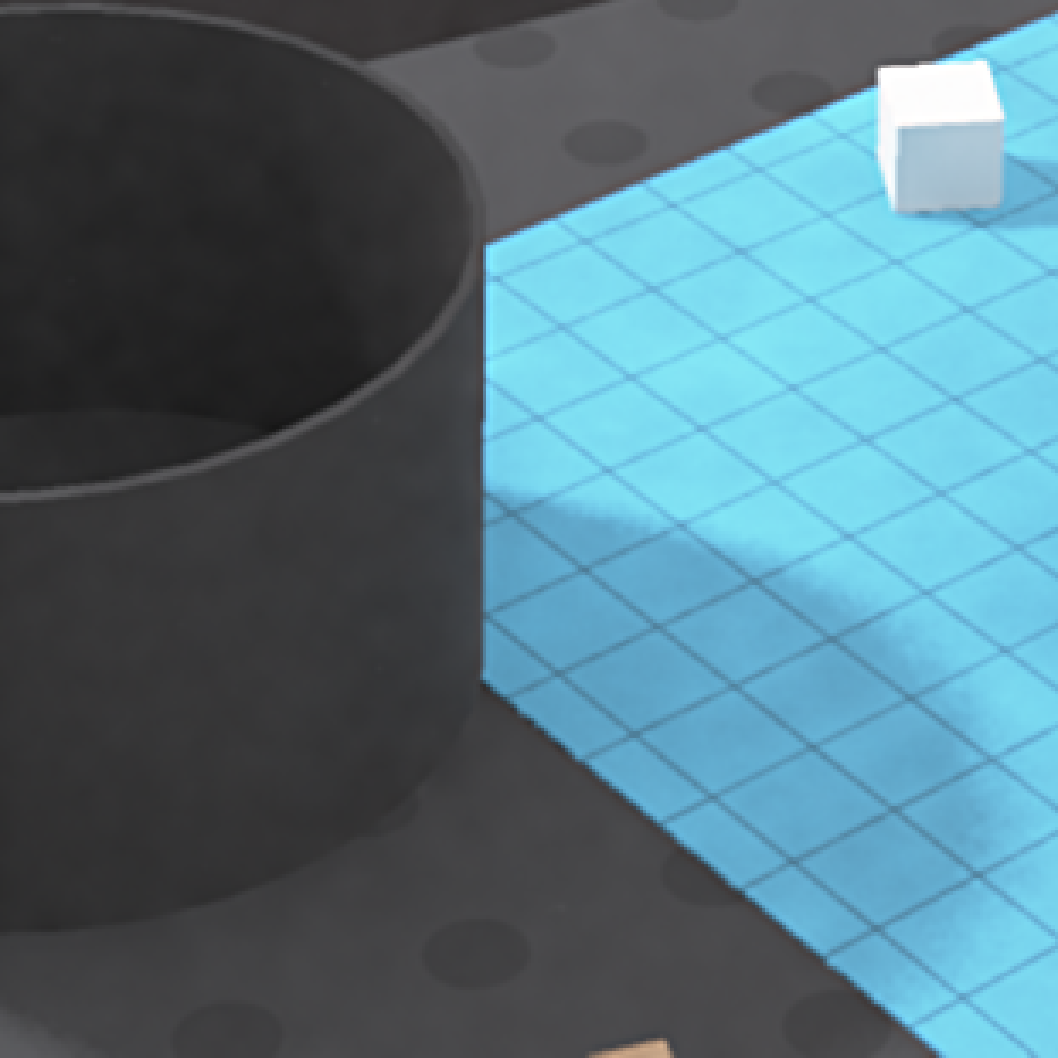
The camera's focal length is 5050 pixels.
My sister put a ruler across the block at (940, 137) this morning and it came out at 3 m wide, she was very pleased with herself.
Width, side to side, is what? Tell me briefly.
About 3 centimetres, going by the photo. Is 3 m a typo?
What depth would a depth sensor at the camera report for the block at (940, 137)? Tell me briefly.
Around 132 centimetres.
